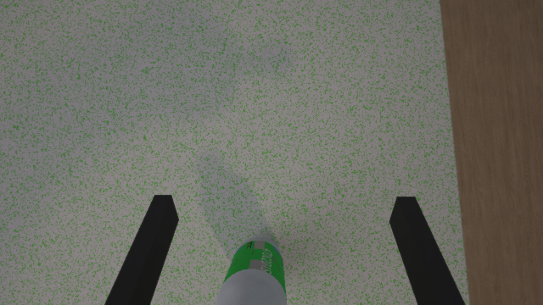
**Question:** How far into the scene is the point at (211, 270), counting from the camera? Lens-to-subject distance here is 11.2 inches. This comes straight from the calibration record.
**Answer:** 11.2 inches

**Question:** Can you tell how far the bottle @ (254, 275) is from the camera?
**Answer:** 7.5 inches

